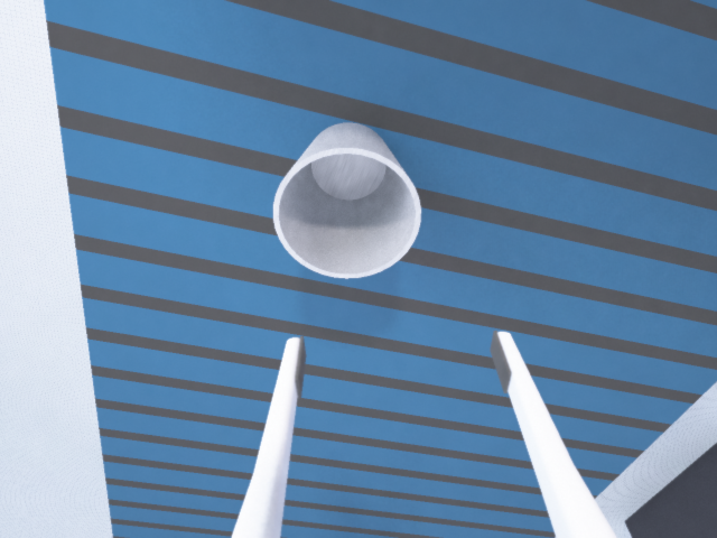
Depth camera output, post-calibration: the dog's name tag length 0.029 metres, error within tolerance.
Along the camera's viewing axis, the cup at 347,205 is 0.32 metres out.
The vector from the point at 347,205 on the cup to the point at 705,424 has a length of 1.99 metres.
